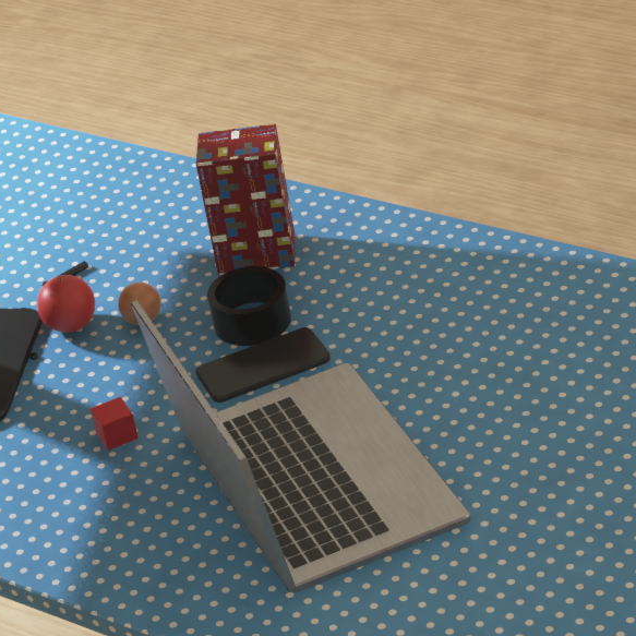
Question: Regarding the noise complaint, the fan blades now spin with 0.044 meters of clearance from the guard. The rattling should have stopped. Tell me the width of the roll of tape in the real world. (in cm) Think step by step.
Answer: Depth: about 285.1 cm
Edges: (210, 313), (287, 298)
Size in pixels = sqrt((287 - 210)^2 + (313 - 298)^2) = 78 px
Focal length: about 2420 px
True size = depth * size in pixels / focal length = 285.1 * 78 / 2420 = 9.2 cm
